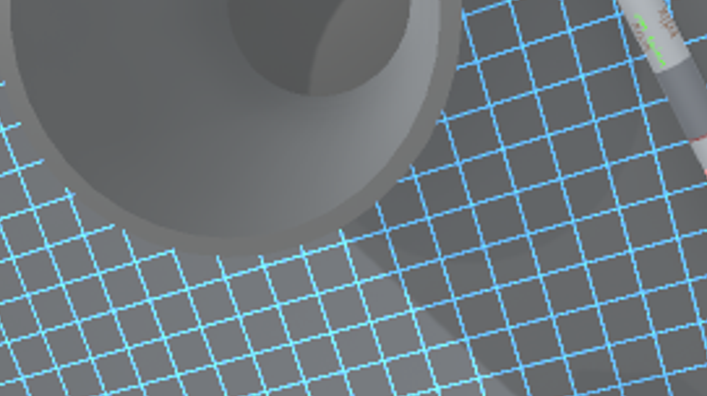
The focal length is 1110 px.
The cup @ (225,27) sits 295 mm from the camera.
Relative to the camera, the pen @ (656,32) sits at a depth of 283 mm.
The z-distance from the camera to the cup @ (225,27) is 295 mm.
